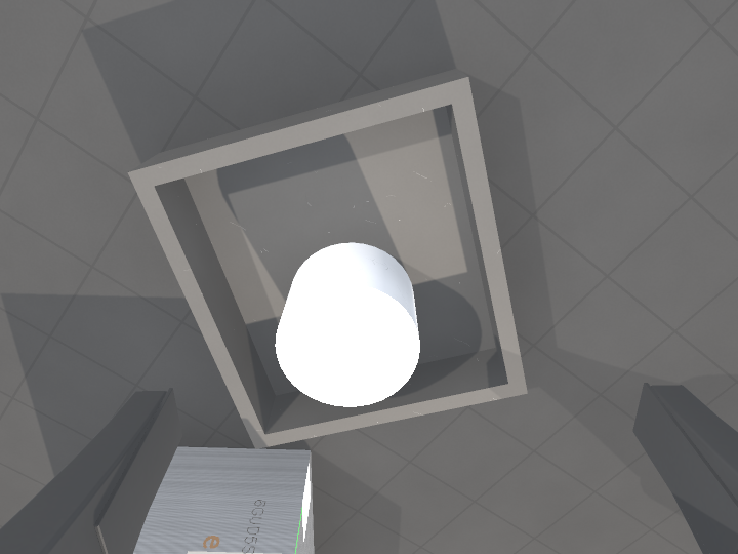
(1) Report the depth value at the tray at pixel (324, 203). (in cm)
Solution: 22 cm
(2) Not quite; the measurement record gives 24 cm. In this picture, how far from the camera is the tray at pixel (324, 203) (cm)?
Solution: 24 cm
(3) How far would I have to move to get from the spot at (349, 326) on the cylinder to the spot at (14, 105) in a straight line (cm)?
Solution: 16 cm
